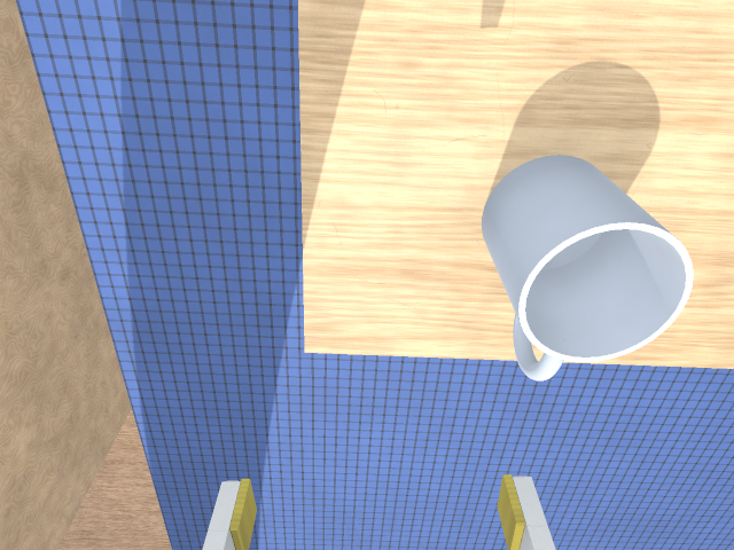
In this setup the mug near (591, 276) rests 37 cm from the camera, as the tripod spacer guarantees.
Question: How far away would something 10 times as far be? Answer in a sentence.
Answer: That comes to 370 cm.

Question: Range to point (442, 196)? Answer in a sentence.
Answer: That's 37.1 cm.

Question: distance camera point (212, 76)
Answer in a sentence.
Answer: It's 32.6 cm away.

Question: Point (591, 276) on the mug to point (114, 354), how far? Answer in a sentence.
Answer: It comes to 109.8 cm.

